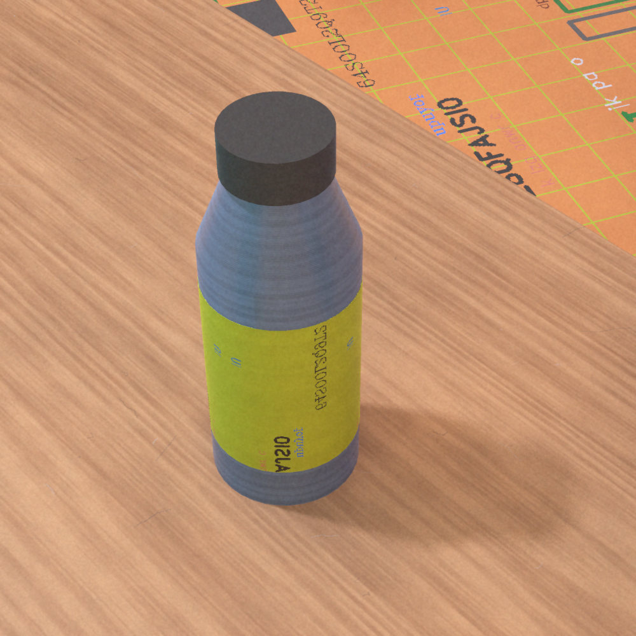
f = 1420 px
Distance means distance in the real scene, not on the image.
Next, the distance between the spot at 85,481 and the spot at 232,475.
4.5 centimetres.

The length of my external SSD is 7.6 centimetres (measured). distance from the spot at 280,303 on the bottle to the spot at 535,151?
21.1 centimetres.

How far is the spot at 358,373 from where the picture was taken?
40 centimetres.

